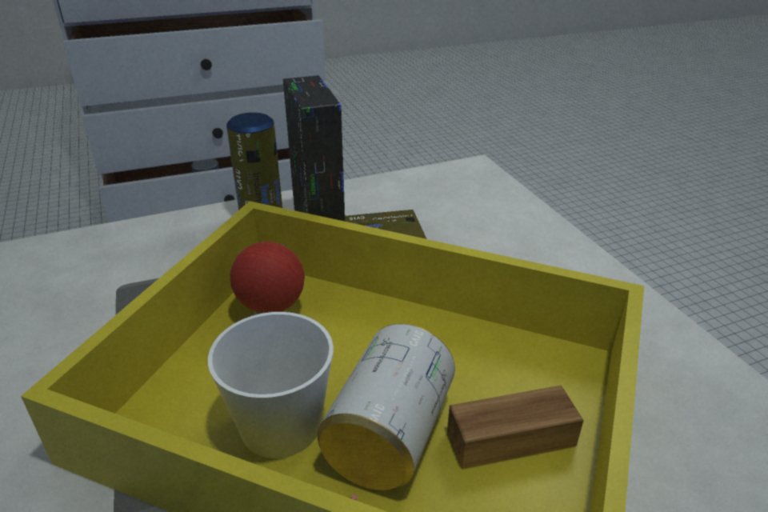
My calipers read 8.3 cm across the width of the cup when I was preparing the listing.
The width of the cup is 8.3 cm.
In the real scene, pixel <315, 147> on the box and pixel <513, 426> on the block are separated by 32 cm, point to point.
